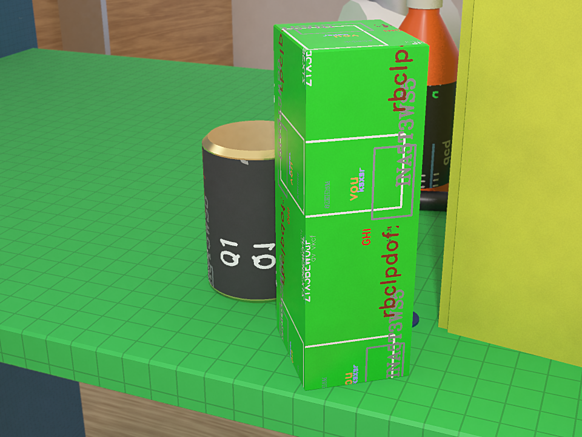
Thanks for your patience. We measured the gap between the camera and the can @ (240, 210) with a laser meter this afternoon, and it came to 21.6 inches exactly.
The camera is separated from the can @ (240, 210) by 21.6 inches.
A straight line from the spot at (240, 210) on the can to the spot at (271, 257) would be 1.5 inches long.
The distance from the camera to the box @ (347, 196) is 17.4 inches.
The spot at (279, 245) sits 20.2 inches from the camera.
